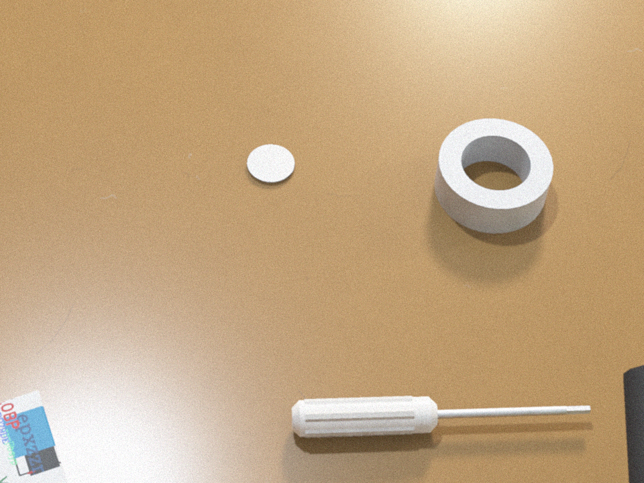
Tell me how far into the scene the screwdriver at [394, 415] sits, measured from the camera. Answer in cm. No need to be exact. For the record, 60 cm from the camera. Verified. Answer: 60
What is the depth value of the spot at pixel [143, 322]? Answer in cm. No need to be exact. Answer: 64
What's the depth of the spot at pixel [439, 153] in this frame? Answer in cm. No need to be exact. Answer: 71
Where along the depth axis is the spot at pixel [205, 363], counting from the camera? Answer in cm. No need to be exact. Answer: 63
